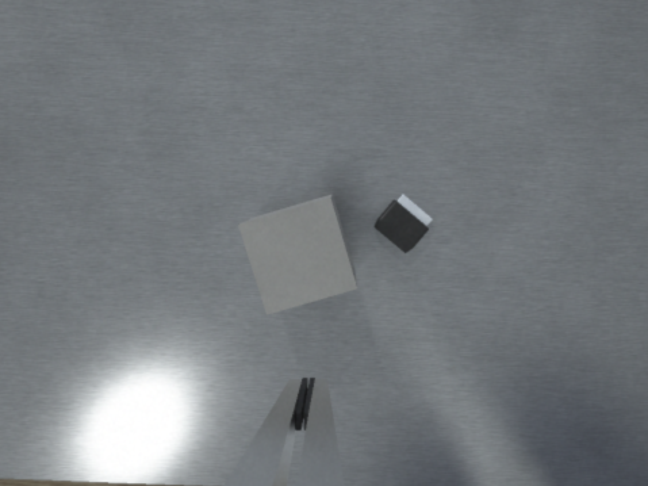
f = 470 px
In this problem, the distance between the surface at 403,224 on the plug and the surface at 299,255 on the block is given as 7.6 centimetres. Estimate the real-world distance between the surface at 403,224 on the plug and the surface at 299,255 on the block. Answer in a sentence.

From the surface at 403,224 on the plug to the surface at 299,255 on the block it is 7.6 centimetres.

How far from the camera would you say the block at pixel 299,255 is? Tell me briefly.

The block at pixel 299,255 sits 25.3 centimetres from the camera.

